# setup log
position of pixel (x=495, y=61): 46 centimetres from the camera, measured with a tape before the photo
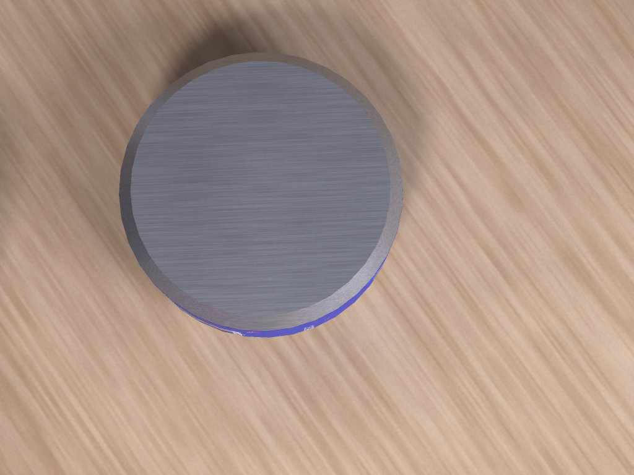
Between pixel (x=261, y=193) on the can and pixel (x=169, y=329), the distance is 6.7 centimetres.
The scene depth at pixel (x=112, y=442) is 43.7 centimetres.
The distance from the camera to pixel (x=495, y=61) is 46 centimetres.
